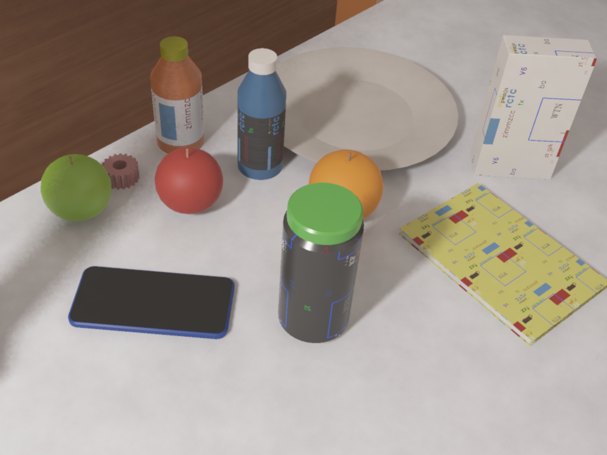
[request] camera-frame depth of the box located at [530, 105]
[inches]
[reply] 33.6
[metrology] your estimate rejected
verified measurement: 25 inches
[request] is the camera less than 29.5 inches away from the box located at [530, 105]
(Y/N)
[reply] Y
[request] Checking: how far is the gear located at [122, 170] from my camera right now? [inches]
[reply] 25.4
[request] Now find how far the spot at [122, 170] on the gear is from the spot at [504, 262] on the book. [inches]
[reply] 12.7
